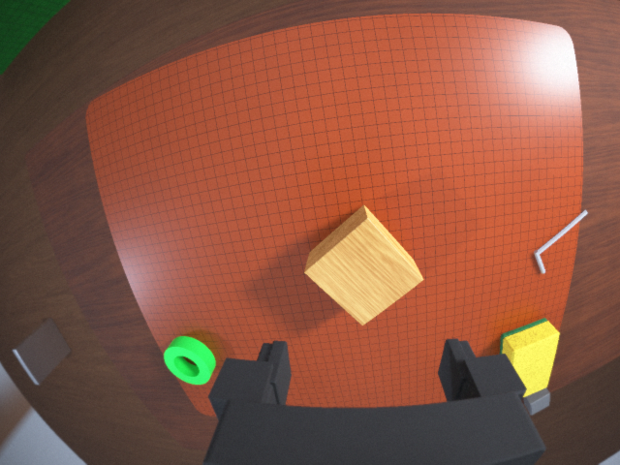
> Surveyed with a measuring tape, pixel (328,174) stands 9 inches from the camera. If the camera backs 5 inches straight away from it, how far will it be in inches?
14
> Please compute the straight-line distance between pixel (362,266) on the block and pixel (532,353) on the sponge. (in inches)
8
